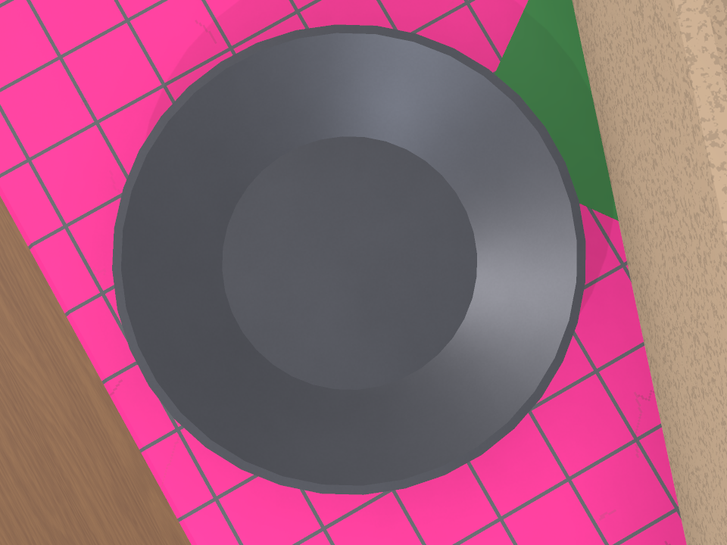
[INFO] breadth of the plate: 158 mm
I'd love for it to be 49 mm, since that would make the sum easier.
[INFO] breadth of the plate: 158 mm
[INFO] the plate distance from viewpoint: 458 mm
